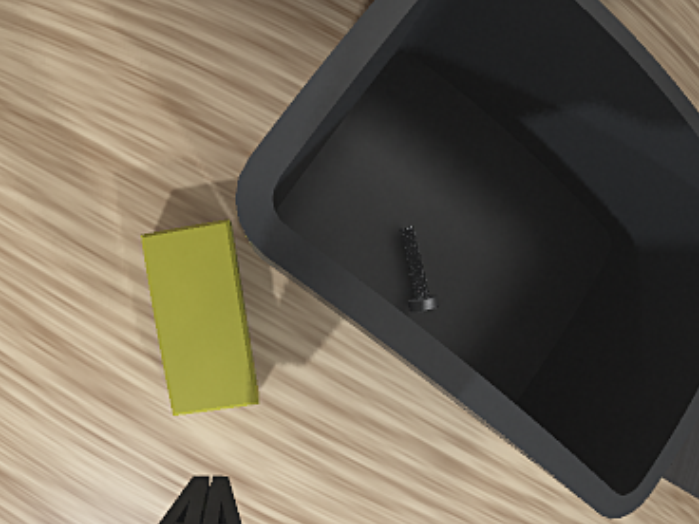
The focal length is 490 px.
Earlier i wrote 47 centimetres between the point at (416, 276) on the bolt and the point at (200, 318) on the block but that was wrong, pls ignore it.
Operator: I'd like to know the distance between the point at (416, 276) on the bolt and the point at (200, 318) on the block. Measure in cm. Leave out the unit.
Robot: 6.5
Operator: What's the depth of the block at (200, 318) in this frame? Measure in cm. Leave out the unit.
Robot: 13.2
